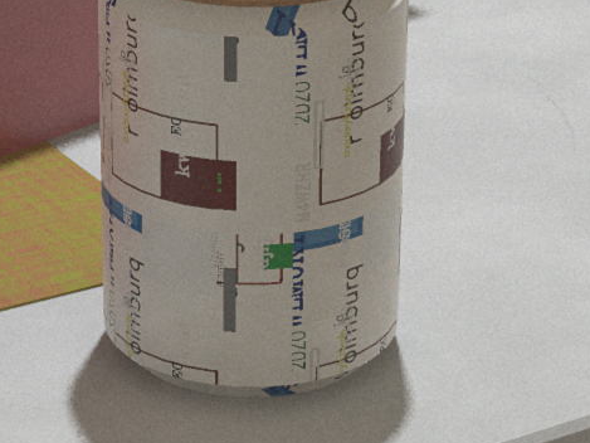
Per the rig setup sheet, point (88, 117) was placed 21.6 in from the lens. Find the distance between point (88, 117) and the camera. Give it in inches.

21.6

